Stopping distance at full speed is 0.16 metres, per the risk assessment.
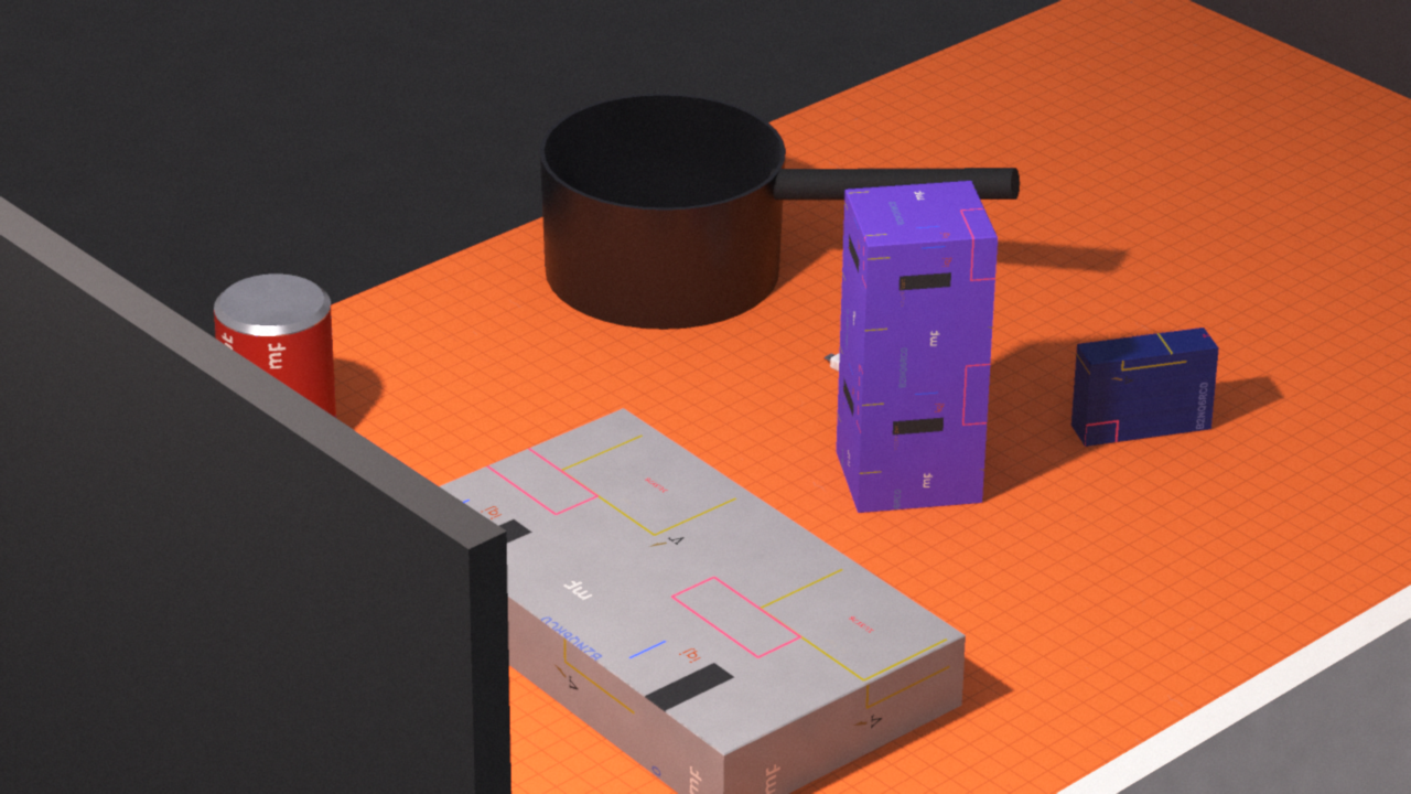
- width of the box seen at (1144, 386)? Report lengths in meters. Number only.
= 0.09
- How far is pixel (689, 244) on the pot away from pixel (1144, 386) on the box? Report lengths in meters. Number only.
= 0.33
